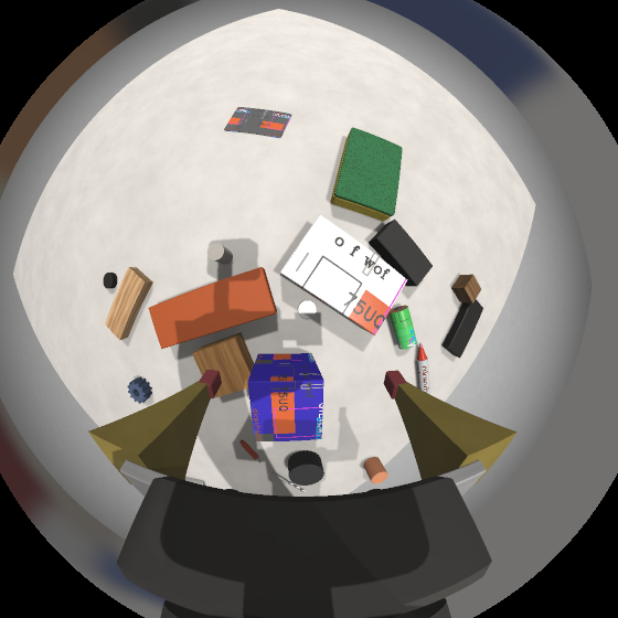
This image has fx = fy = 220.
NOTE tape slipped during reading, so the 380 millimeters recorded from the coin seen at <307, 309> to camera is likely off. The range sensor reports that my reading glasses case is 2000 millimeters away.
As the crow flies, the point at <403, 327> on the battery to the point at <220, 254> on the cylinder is 220 millimeters.
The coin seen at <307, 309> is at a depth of 252 millimeters.
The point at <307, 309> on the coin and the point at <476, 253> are 295 millimeters apart.
